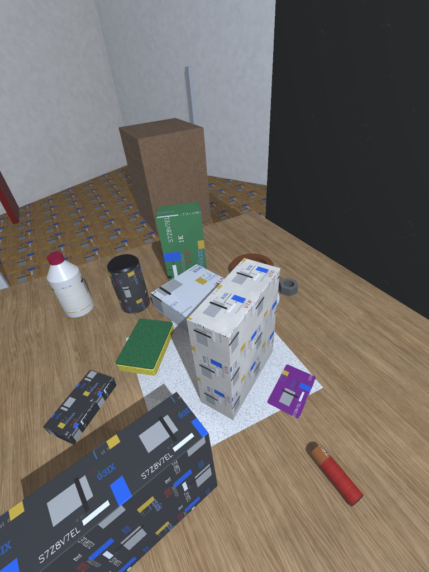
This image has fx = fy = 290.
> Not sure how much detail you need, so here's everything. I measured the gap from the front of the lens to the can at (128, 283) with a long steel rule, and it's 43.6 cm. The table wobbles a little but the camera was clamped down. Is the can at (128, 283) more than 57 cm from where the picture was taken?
no
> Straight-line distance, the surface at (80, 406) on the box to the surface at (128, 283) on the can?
I get 17.6 cm.
